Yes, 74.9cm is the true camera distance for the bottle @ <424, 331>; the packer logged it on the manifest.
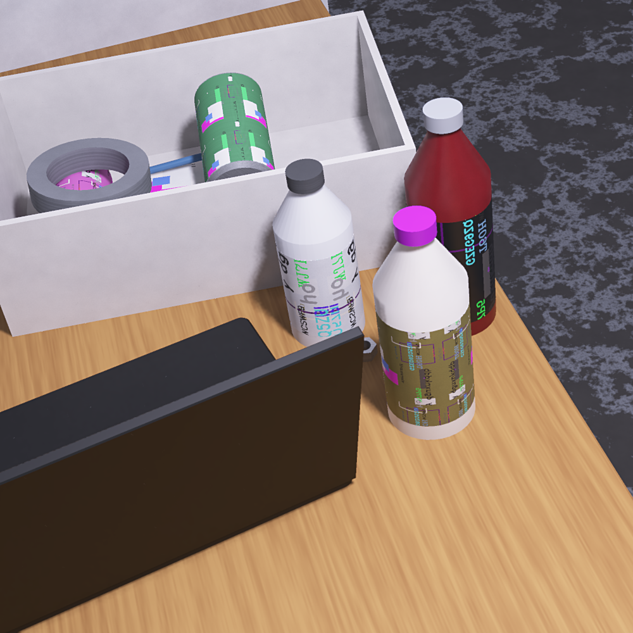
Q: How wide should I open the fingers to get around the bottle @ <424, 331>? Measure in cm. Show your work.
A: Distance ≈ 74.9 cm (your figure)
Edges: (377, 328), (469, 317)
Apparent span = √((469 - 377)² + (328 - 317)²) = 93 px
Focal length ≈ 1250 px
Actual span = distance × apparent span / focal length = 74.9 × 93 / 1250 = 5.6 cm
